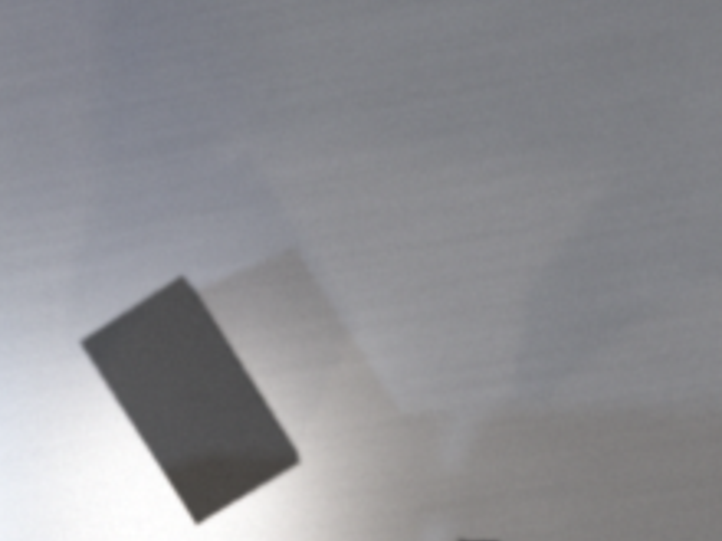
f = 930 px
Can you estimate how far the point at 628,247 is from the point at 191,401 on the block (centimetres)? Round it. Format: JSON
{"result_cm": 10}

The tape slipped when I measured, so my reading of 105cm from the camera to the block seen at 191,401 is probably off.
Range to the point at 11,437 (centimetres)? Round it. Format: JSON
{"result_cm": 18}

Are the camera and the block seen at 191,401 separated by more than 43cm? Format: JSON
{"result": false}

